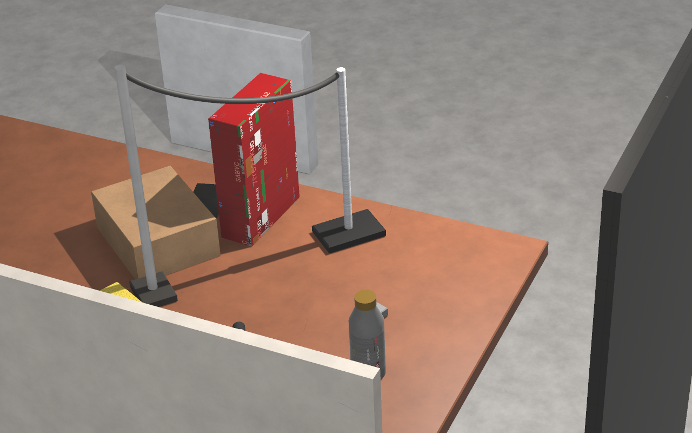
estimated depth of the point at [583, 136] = 4.07m
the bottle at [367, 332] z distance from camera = 1.99m
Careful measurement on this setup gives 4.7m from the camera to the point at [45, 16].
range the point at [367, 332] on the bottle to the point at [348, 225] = 0.35m
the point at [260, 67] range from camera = 3.76m
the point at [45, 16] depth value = 4.7m
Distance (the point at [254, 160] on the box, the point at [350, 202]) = 0.16m
